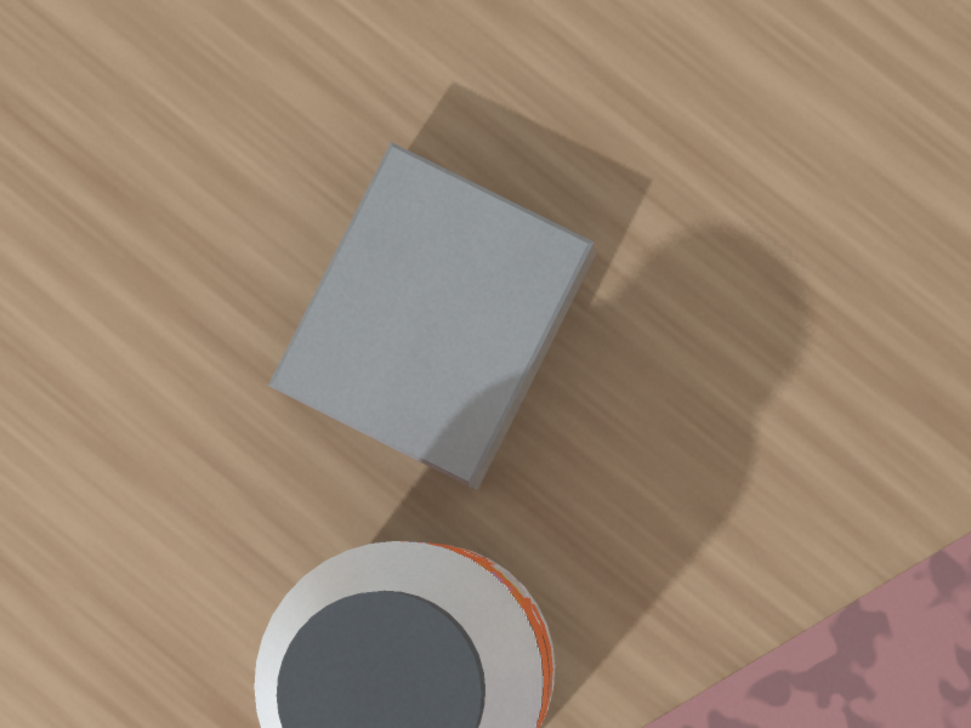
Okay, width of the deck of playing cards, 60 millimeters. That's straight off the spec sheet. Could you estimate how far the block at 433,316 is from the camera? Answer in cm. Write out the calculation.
True span ≈ 4.1 cm
Edges: (330, 263), (538, 368)
Apparent span = √((538 − 330)² + (368 − 263)²) = 233 px
Focal length ≈ 3100 px
Depth = focal length × true span / apparent span = 3100 × 4.1 / 233 = 54.5 cm
